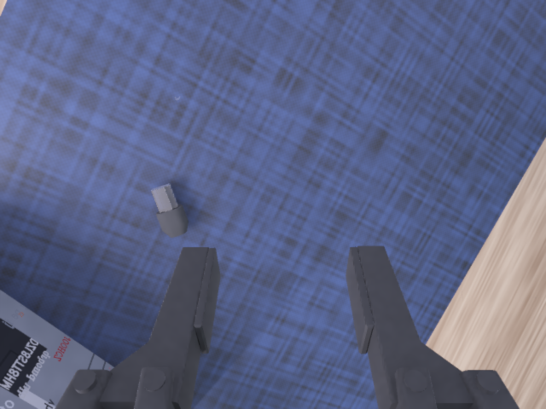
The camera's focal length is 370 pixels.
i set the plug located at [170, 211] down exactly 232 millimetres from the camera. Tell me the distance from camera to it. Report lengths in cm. 23.2 centimetres.
